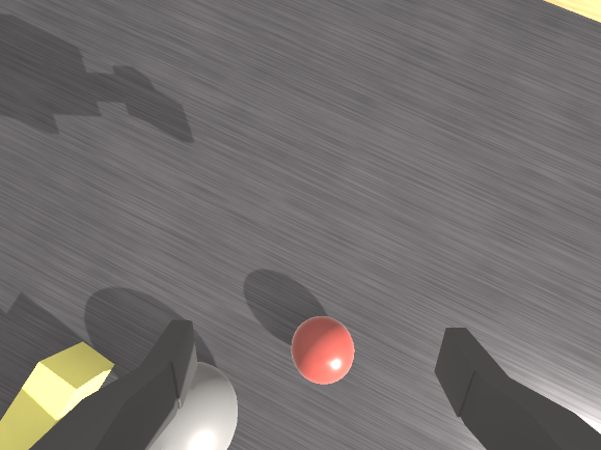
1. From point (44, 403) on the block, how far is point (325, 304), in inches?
About 7.8 inches.
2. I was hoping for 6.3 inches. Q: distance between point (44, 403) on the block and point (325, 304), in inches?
About 7.8 inches.
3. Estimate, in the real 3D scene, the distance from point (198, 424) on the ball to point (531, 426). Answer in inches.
About 6.4 inches.
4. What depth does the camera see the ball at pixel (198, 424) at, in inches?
About 6.8 inches.
